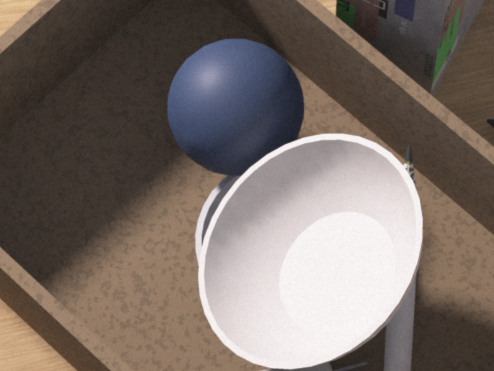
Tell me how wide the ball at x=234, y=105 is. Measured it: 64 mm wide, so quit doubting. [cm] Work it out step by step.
Physical size: about 6.4 cm, as given
No estimate is needed, so the answer is 6.4 cm.
